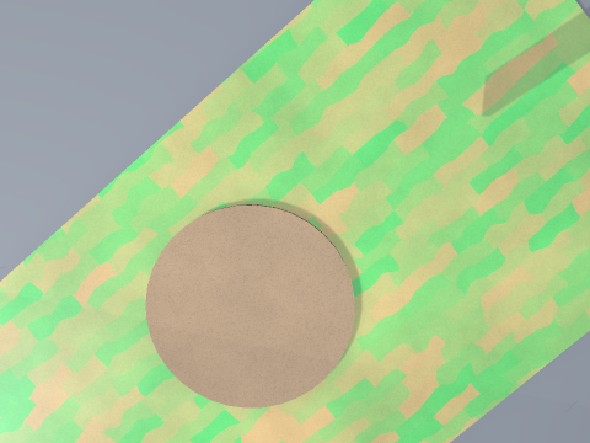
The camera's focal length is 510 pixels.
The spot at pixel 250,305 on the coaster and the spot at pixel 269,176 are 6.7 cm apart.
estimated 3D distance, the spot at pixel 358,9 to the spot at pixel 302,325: 16.1 cm.
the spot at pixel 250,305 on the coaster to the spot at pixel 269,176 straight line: 6.7 cm.
